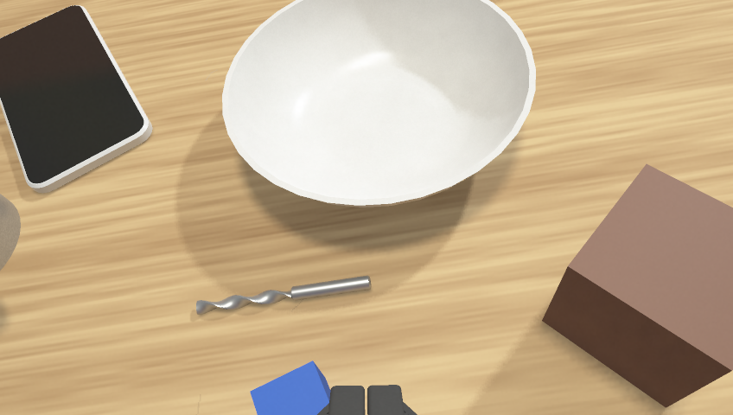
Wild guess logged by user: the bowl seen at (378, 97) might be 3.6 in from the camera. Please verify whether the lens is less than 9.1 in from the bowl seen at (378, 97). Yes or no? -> no
